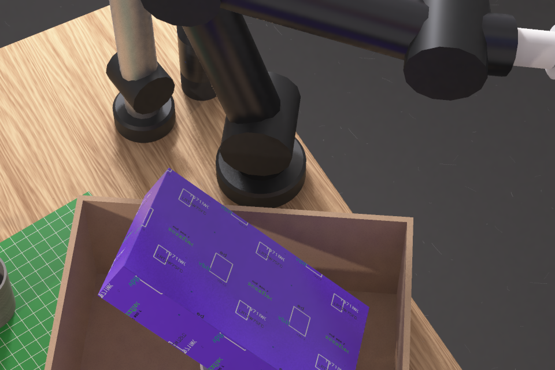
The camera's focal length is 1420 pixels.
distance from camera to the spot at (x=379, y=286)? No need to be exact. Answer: 1.8 m
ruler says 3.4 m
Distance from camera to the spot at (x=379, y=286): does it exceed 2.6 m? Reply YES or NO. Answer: YES
